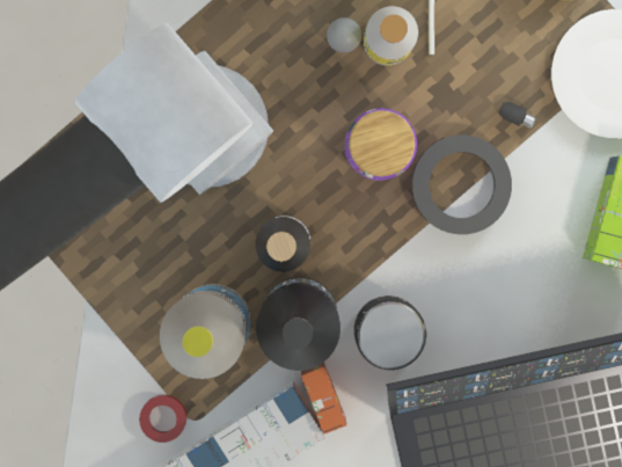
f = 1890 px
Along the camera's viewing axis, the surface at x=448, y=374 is 2 metres out.
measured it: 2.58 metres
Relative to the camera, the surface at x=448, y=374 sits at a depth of 2.58 metres.
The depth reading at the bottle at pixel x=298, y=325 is 2.43 metres.
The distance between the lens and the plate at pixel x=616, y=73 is 2.82 metres.
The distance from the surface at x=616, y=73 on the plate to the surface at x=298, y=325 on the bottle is 0.71 metres.
